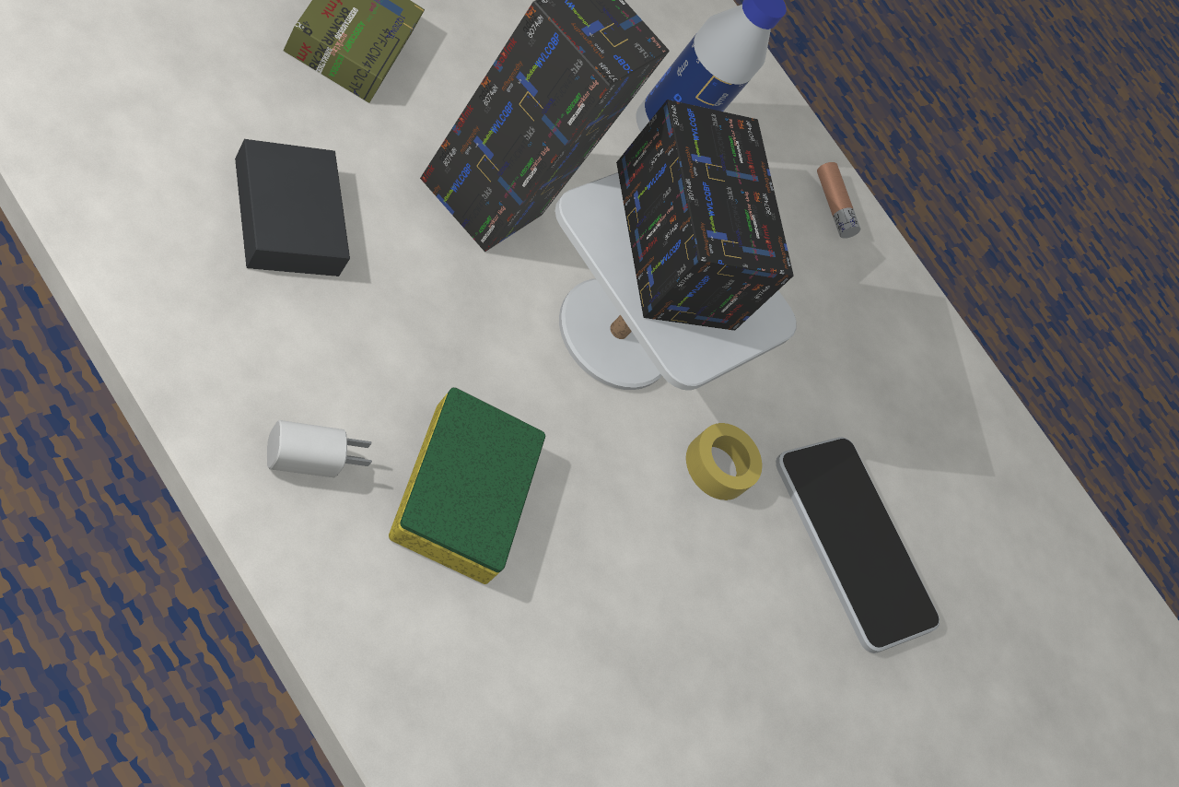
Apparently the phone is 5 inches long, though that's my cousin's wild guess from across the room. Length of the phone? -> Around 6 inches
